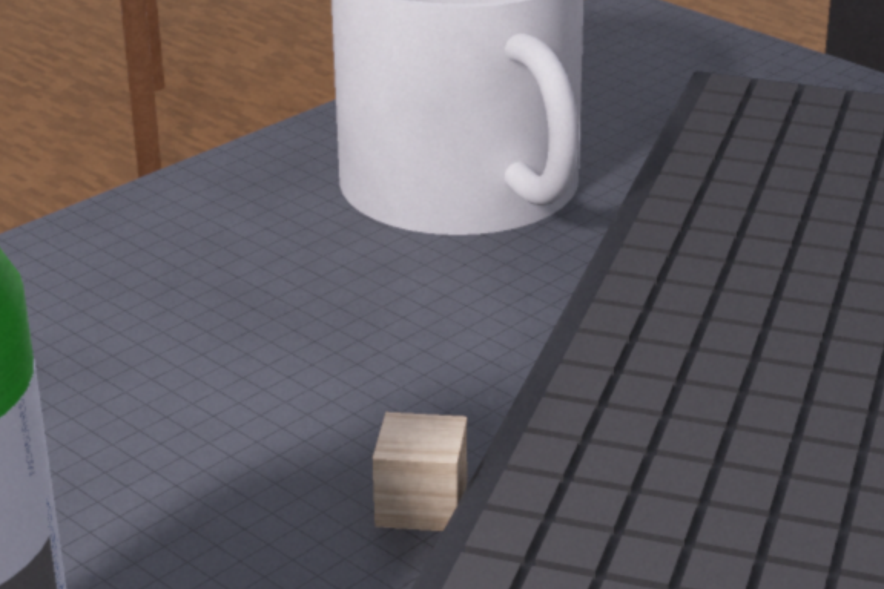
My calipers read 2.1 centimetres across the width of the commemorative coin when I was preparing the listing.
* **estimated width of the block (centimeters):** 2.5
